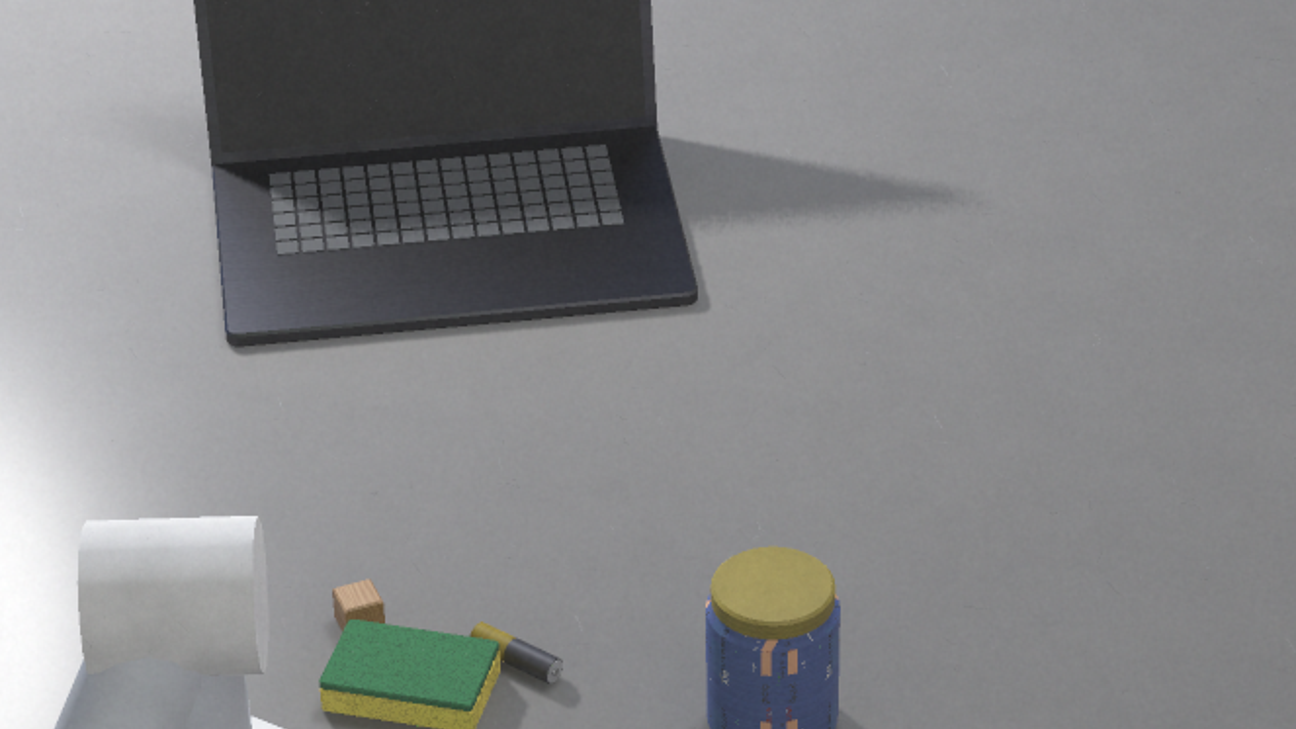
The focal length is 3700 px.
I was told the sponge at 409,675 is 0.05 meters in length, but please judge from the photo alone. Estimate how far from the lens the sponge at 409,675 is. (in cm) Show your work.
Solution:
Physical span ≈ 10.9 cm
Opposite edges: (330, 663), (492, 688)
Span in pixels = sqrt((492 - 330)^2 + (688 - 663)^2) = 164 px
Distance = focal length * physical span / span in pixels = 3700 * 10.9 / 164 = 245.9 cm
